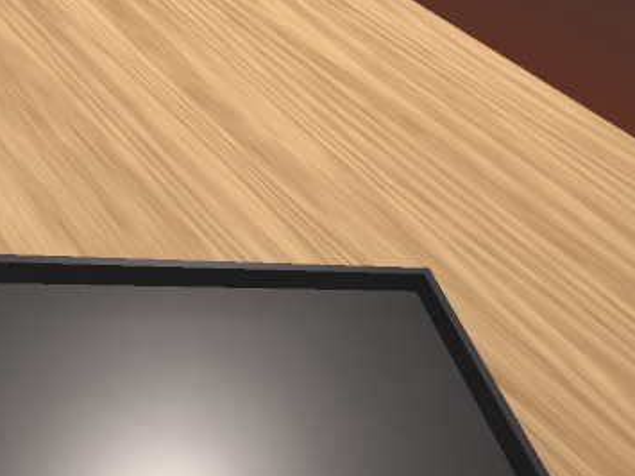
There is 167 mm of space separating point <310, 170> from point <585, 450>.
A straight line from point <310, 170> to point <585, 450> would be 167 mm long.
